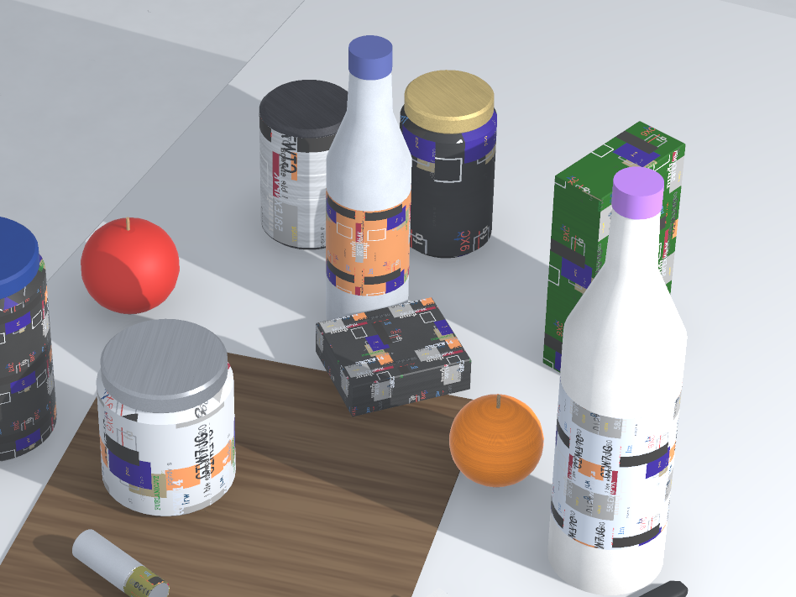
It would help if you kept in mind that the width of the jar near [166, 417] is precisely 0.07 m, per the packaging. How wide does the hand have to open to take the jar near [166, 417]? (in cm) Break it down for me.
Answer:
Real size = 7.0 cm (as stated)
There's nothing to calculate: the width is 7.0 cm.
